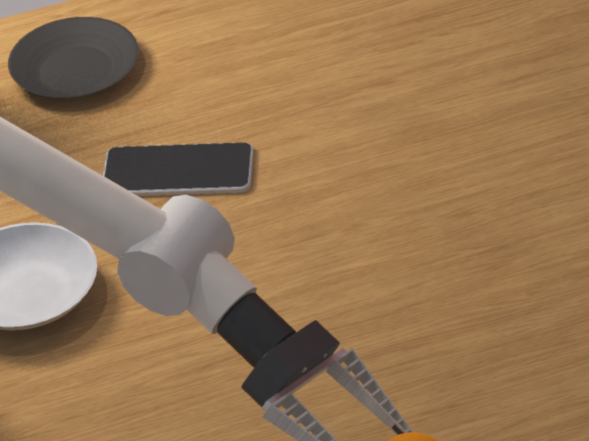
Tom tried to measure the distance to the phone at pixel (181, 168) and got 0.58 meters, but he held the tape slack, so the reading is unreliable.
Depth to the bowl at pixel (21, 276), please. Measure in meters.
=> Roughly 2.34 meters
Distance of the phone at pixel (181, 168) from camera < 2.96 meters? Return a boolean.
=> True
